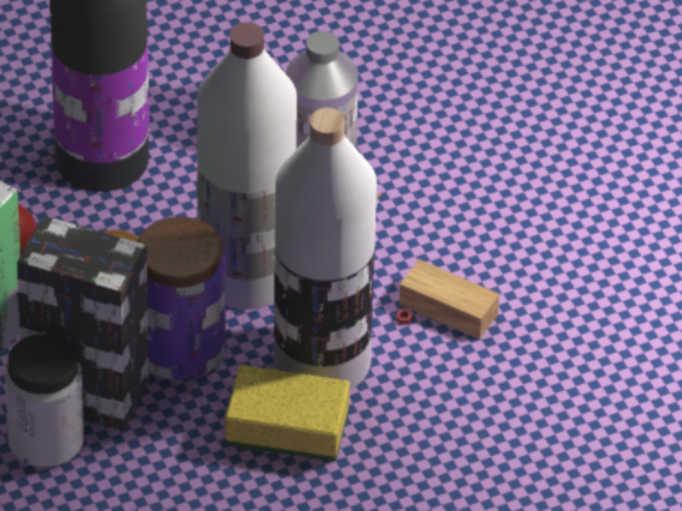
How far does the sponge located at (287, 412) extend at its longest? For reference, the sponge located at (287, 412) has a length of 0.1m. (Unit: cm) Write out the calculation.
Physical size = 10.0 cm (from the question)
Answer: 10.0 cm
